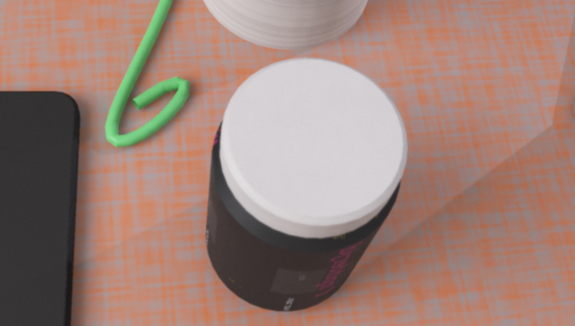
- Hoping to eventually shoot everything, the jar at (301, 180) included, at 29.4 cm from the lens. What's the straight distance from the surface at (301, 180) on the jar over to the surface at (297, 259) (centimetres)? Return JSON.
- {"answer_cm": 3.2}
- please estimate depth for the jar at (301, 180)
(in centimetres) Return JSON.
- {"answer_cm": 23.6}
